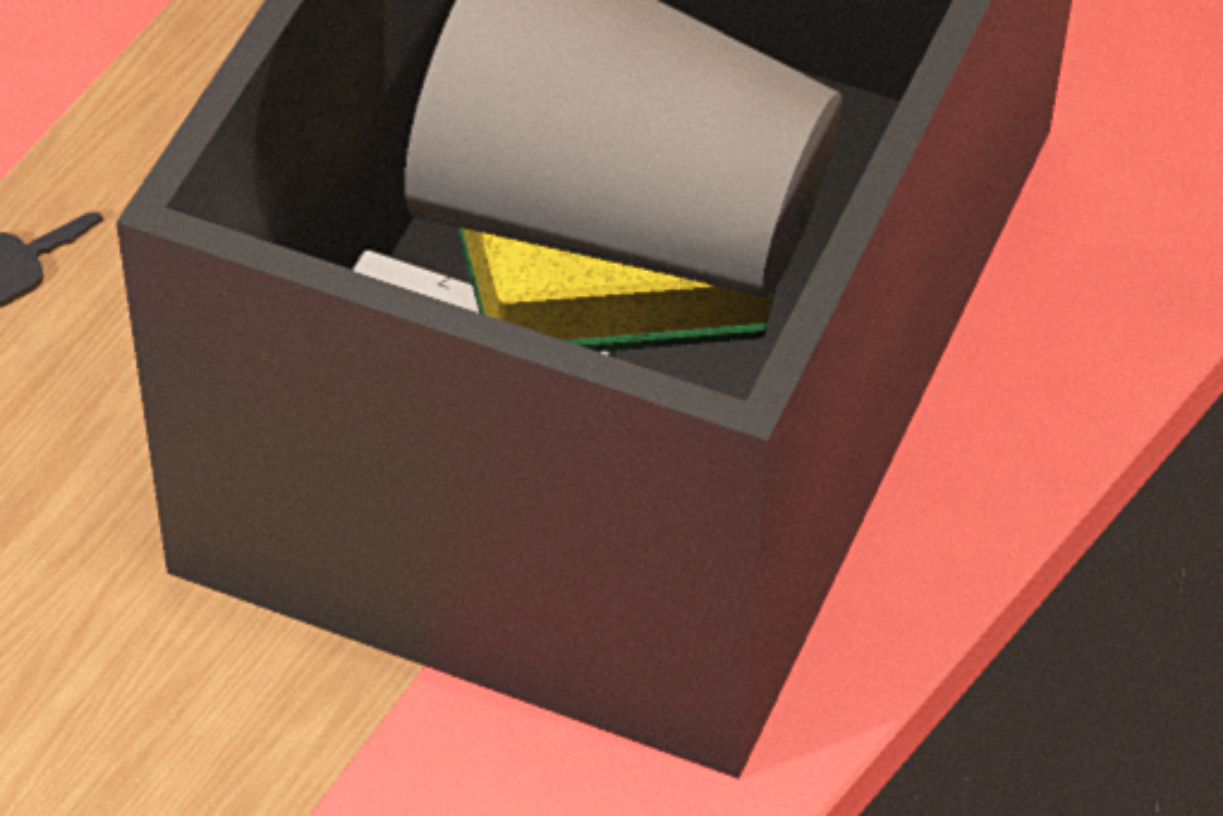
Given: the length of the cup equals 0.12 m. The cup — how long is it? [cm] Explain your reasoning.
True size = 12.0 cm (from the question)
No estimate is needed, so the answer is 12.0 cm.
